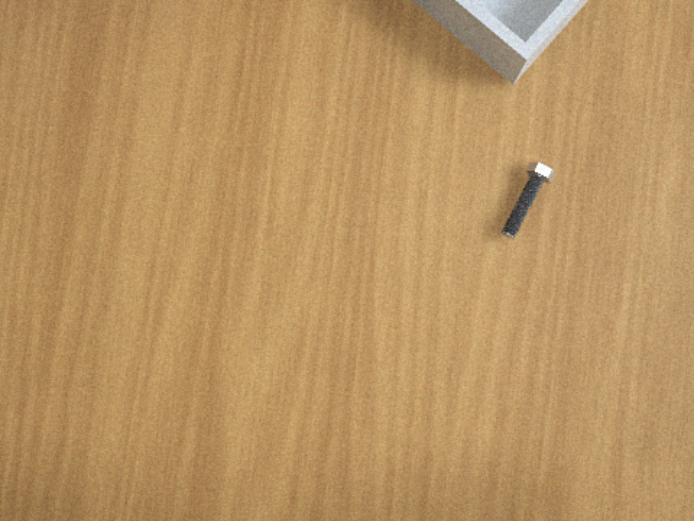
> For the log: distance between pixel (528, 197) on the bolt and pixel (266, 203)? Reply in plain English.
Close to 6.8 cm.
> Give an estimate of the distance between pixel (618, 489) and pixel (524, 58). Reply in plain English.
~10.9 cm
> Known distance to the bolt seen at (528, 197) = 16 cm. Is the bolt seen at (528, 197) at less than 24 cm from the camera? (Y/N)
Y
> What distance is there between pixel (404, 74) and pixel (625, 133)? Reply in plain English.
Straight line: 5.9 cm.
